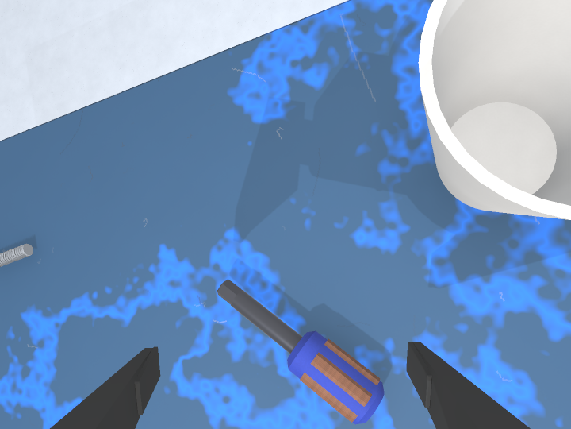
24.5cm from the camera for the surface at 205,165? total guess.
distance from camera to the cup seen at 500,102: 19cm
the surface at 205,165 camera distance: 23.4cm
